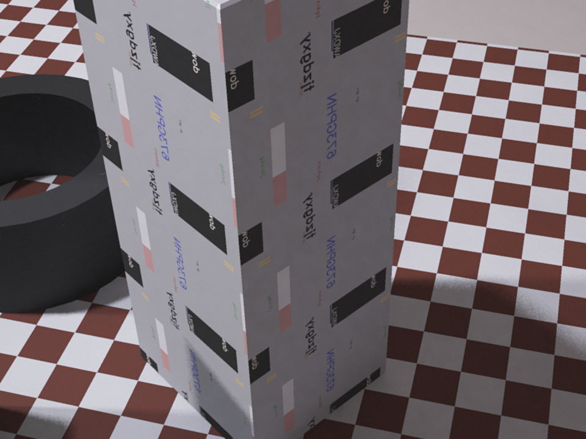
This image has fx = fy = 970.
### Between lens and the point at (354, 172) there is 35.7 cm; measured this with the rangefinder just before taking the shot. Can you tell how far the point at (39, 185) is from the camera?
The camera is 56.9 cm from the point at (39, 185).

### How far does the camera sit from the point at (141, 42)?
The camera is 31.7 cm from the point at (141, 42).

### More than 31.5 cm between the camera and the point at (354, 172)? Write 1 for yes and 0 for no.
1

